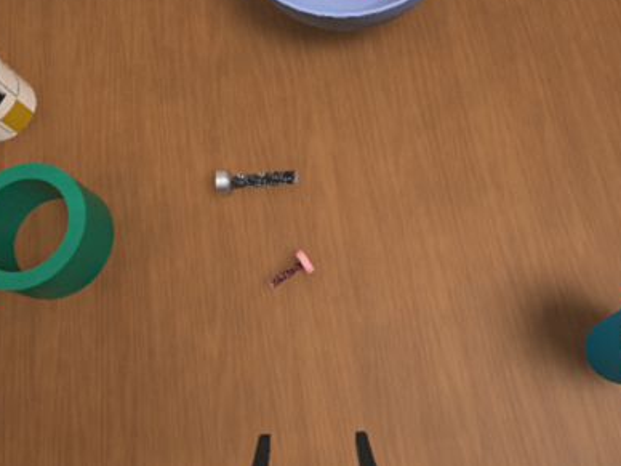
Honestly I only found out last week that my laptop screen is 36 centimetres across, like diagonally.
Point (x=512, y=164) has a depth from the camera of 43.9 centimetres.
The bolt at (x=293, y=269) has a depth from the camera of 42.3 centimetres.
